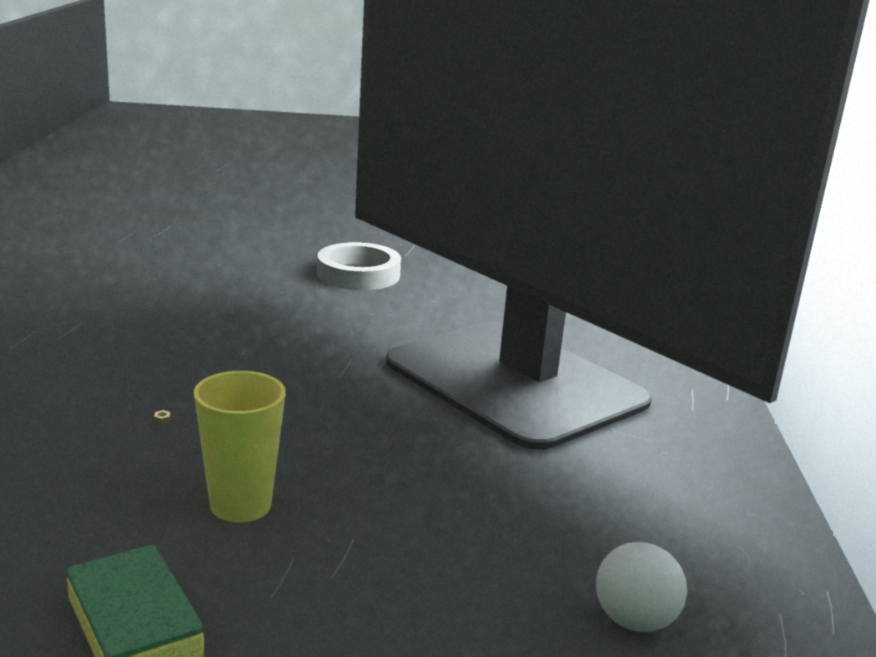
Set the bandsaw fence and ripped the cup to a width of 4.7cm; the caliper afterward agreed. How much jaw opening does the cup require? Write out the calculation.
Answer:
Physical span ≈ 4.7 cm (from the question)
No estimate is needed, so the answer is 4.7 cm.
